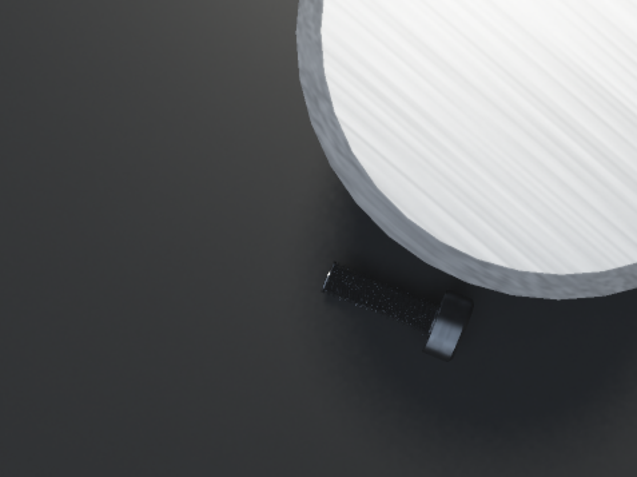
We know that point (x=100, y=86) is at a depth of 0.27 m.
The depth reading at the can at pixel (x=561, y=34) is 0.151 m.
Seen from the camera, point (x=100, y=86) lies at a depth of 0.27 m.
